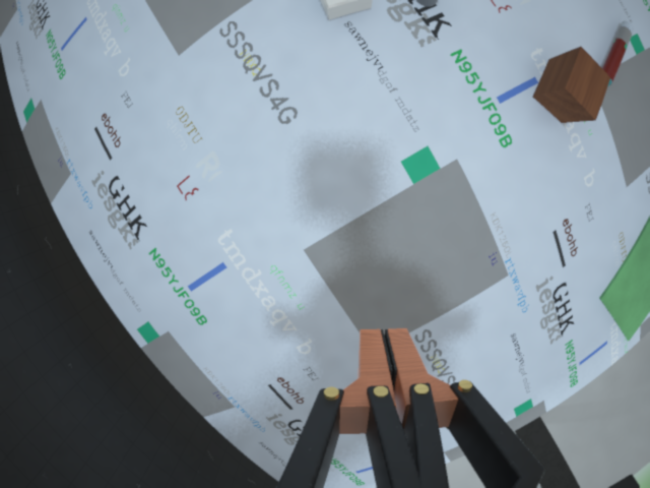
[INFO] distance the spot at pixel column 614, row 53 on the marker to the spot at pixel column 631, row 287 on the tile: 0.193 meters
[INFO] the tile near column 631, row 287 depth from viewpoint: 0.175 meters
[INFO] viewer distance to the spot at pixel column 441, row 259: 0.185 meters
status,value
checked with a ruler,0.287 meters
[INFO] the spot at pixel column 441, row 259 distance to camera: 0.287 meters
